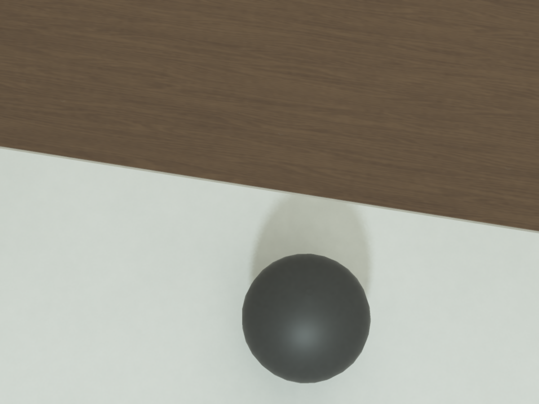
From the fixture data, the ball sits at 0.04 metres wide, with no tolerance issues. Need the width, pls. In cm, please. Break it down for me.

Real size ≈ 4.0 cm (as stated)
There's nothing to calculate: the width is 4.0 cm.
